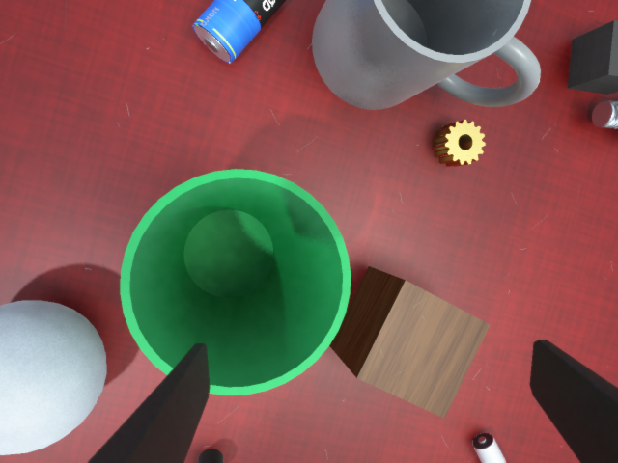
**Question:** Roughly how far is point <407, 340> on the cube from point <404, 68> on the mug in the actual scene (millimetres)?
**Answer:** 128 millimetres

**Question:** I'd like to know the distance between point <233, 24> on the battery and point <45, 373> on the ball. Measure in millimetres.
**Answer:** 180 millimetres

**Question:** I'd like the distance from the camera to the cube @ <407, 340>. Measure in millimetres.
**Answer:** 225 millimetres

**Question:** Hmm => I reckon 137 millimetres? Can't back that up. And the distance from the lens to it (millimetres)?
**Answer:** 225 millimetres

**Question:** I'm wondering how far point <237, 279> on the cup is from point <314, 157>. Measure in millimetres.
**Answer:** 83 millimetres

